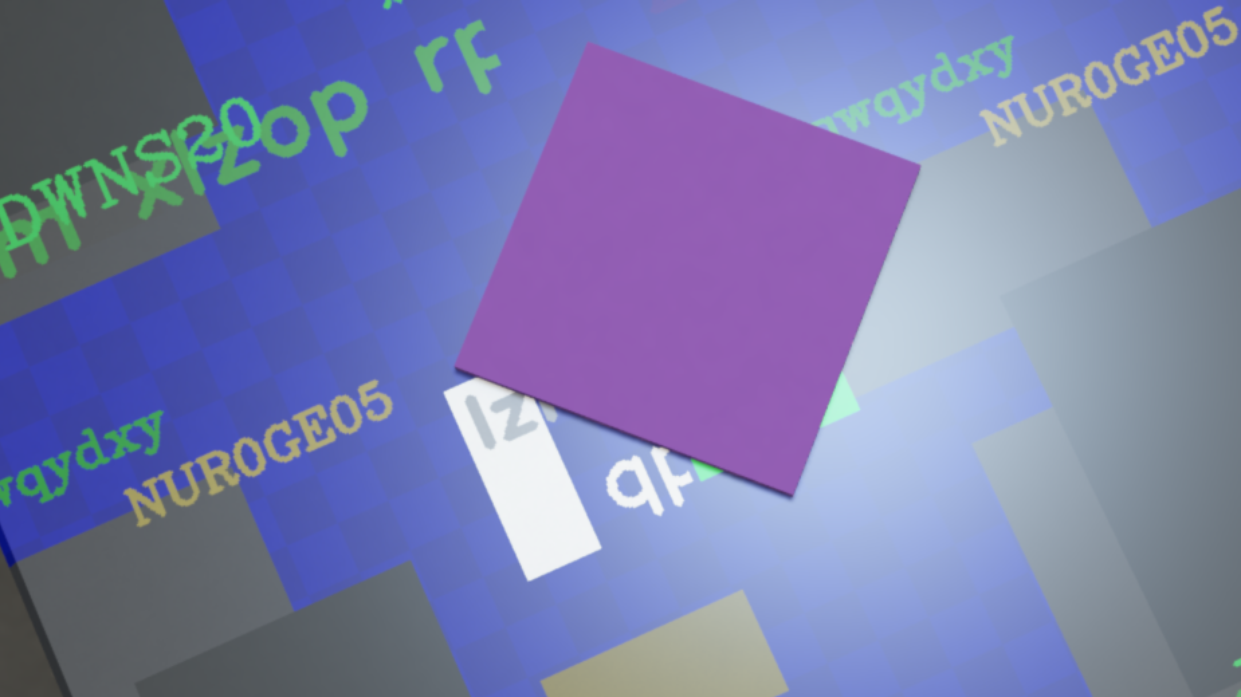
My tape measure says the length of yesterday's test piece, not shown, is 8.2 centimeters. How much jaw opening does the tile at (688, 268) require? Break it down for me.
Distance from the camera ≈ 44.7 cm
Endpoints: (521, 202), (857, 332)
Apparent size = √((857 − 521)² + (332 − 202)²) = 360 px
Focal length ≈ 2500 px
Real size = distance from the camera × apparent size ÷ focal length = 44.7 × 360 ÷ 2500 = 6.4 cm
